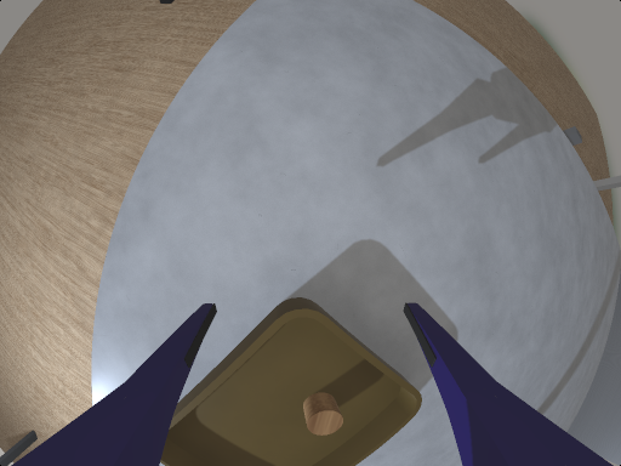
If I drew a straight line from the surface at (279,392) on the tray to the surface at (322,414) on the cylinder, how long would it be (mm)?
About 44 millimetres, straight-line.
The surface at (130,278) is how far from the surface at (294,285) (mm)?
I'd say 146 millimetres.
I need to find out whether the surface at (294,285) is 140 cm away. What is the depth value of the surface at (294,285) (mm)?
188 millimetres, roughly.
